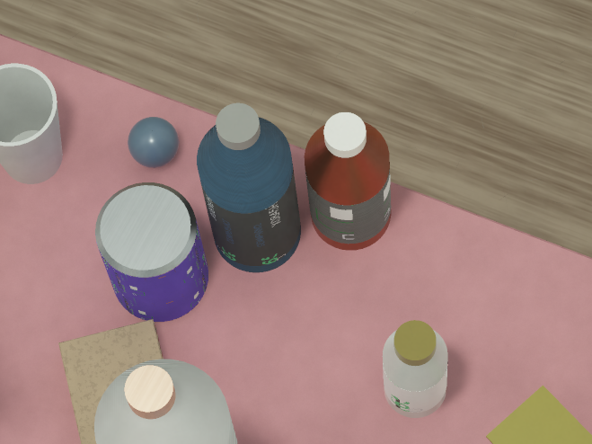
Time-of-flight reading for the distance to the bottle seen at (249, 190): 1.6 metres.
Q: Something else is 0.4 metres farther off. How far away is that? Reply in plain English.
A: That comes to 2 metres.
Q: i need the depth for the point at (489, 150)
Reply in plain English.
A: In camera coordinates, the point at (489, 150) has a depth of 2.66 metres.
